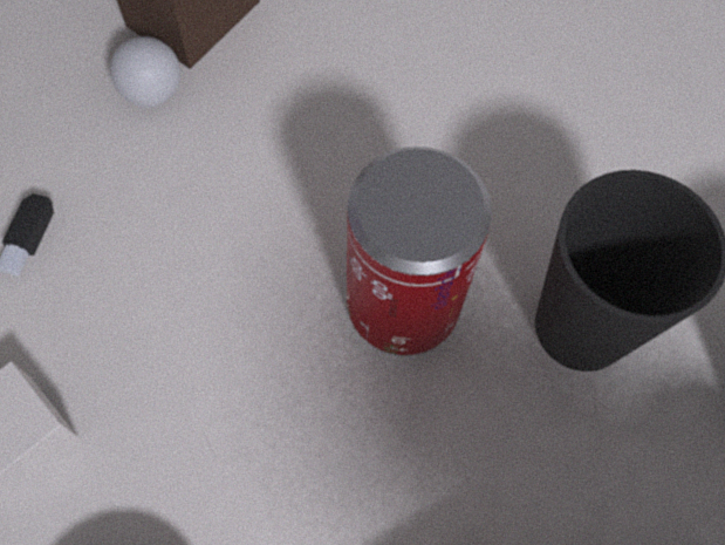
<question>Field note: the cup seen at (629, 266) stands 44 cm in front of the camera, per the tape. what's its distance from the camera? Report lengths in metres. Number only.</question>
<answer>0.44</answer>
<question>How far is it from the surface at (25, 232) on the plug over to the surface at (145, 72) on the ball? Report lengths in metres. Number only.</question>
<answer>0.113</answer>
